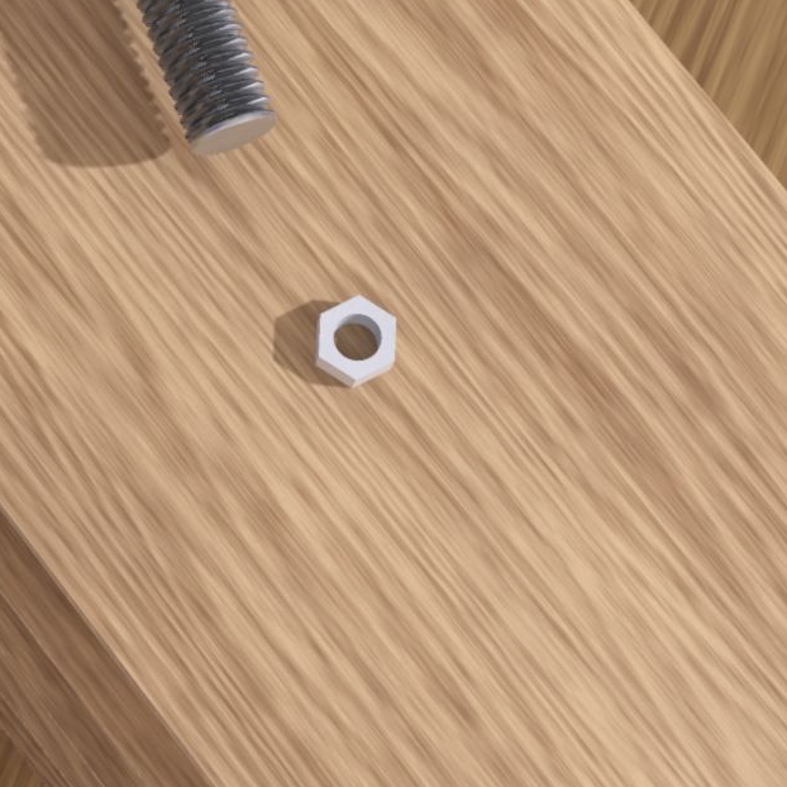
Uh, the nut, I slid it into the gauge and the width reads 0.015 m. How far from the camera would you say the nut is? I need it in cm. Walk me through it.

Physical size = 1.5 cm (as stated)
Edges: (319, 318), (391, 363)
Size in pixels = √((391 - 319)² + (363 - 318)²) = 85 px
Focal length ≈ 3020 px
Distance from the camera = focal length · physical size / size in pixels = 3020 · 1.5 / 85 = 53.3 cm
